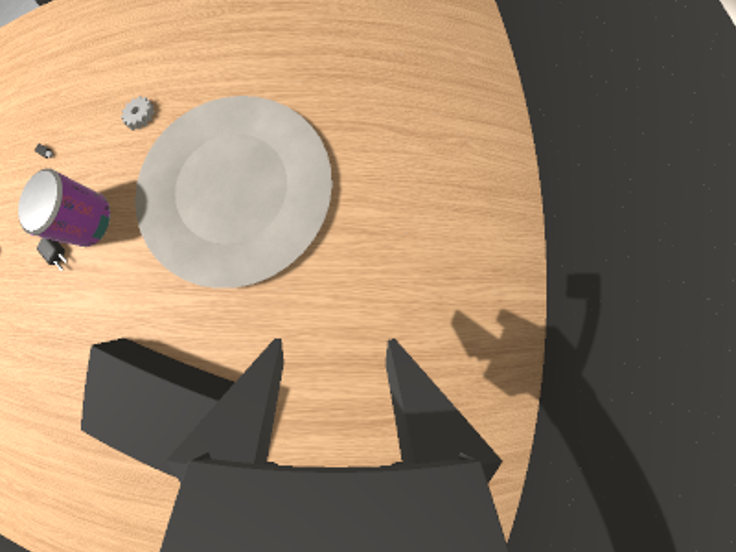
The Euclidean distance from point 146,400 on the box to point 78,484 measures 283mm.
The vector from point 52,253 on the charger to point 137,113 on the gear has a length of 216mm.
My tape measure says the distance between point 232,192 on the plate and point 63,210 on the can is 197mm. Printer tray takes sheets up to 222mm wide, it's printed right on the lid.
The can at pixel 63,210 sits 233mm from the camera.
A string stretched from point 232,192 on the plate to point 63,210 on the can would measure 197mm.
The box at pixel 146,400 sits 261mm from the camera.
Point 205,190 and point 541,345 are 483mm apart.
